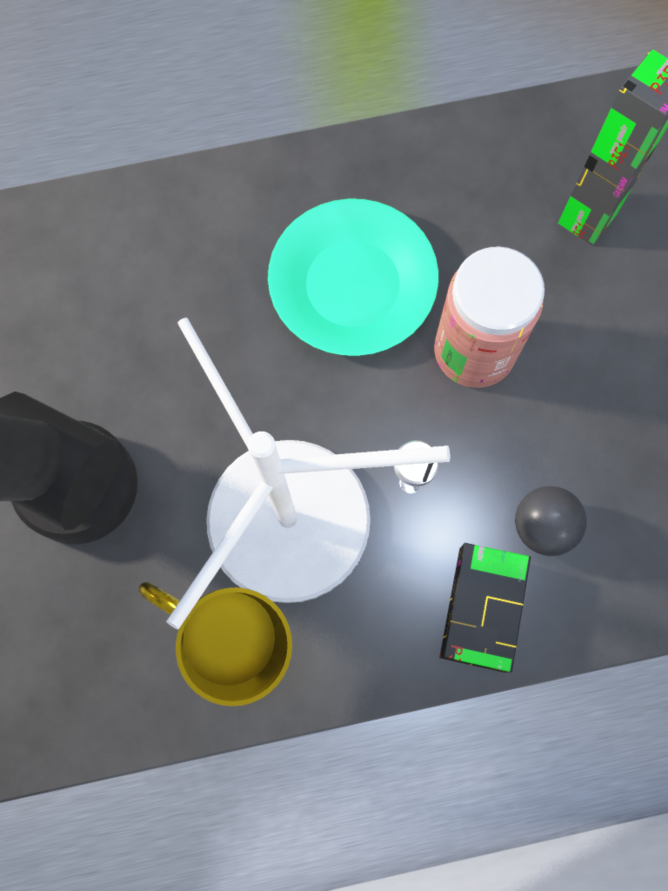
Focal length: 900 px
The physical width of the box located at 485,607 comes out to 0.057 meters.
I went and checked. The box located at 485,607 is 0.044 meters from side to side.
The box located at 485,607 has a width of 0.044 meters.
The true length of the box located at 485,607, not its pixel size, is 0.072 meters.
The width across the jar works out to 0.054 meters.
